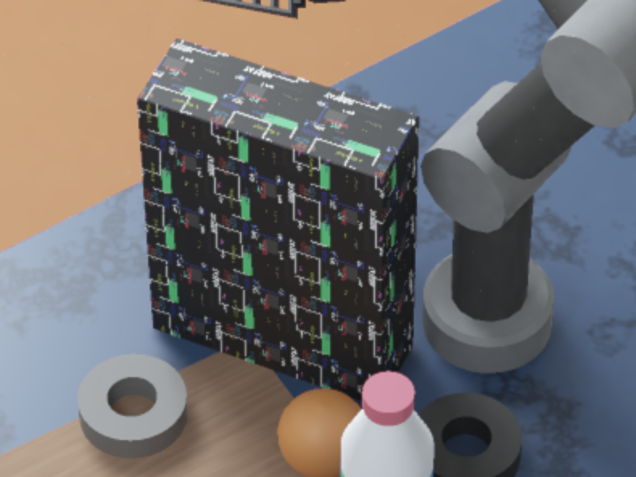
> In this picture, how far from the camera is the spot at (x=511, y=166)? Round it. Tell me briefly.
Estimated at 198 cm.
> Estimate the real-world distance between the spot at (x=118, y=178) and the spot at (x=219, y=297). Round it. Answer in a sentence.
I get 118 cm.
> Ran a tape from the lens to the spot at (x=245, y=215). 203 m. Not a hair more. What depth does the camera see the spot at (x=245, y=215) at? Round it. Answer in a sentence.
About 203 cm, going by the photo. Is 203 m a typo?
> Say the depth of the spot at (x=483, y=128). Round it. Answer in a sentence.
Its depth is about 199 cm.
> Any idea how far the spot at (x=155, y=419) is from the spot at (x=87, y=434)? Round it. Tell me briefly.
Just about 5 cm.
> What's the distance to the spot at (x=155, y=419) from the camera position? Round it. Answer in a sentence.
The camera is 208 cm from the spot at (x=155, y=419).
